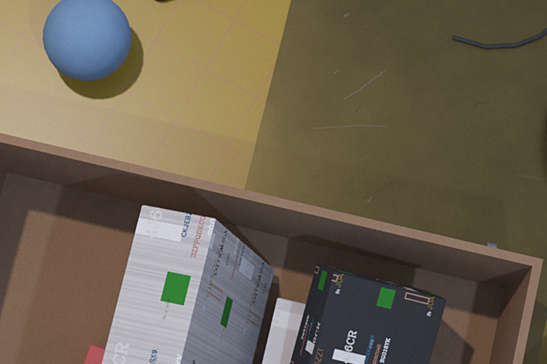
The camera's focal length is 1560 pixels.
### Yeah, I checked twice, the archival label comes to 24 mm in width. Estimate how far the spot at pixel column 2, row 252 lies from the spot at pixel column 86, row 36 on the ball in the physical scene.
Somewhere around 176 mm.

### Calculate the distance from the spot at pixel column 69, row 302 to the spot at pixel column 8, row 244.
approx 65 mm

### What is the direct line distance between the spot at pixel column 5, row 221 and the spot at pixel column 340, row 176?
Looks like 258 mm.

